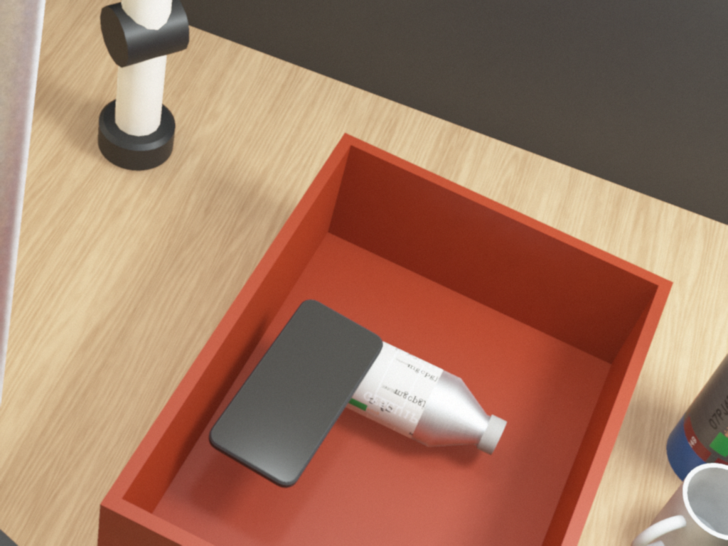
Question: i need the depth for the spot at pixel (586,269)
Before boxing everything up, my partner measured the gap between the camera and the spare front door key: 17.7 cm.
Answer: roughly 110.6 cm

